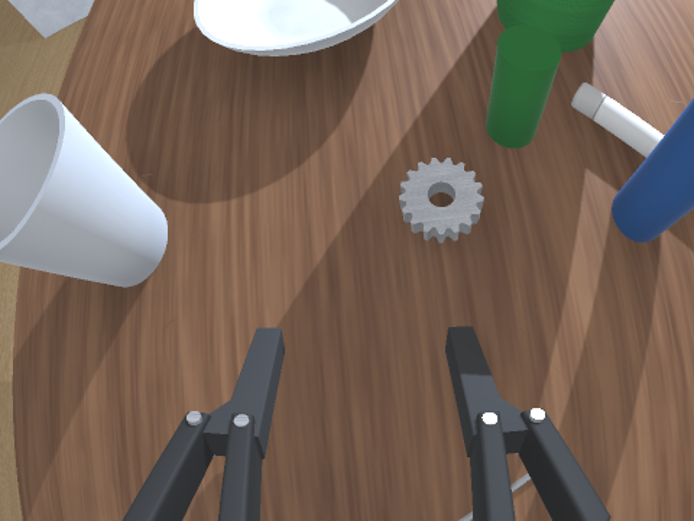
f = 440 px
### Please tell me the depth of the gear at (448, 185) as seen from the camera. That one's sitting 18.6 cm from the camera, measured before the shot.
You said it's 18.6 cm.

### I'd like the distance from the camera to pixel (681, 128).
It's 10.9 cm away.

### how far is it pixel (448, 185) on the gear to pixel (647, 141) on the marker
I get 10.2 cm.

